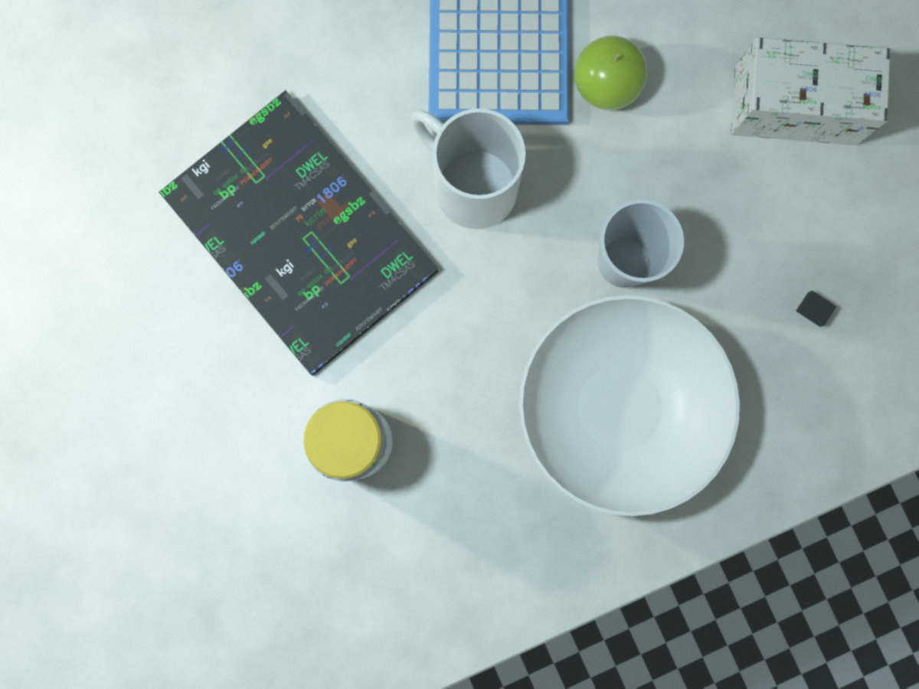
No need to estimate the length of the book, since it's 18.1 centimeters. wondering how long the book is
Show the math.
True size = 18.1 cm (from the question)
There's nothing to calculate: the length is 18.1 cm.
